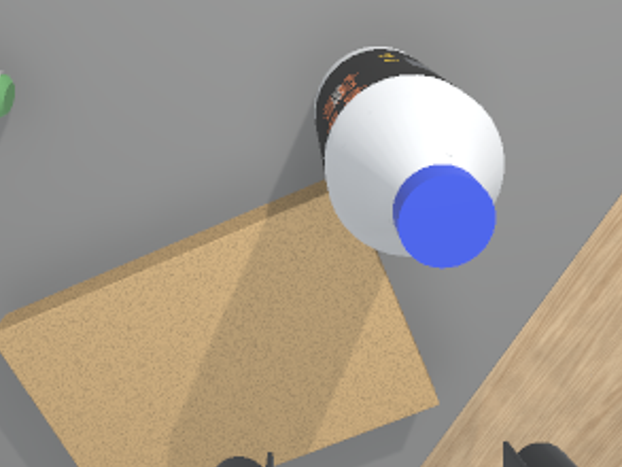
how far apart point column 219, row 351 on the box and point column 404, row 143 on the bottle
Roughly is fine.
9 in
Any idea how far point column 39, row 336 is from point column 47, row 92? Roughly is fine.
5 in
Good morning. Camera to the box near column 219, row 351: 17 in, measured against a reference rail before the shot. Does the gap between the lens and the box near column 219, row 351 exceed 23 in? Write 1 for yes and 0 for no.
0
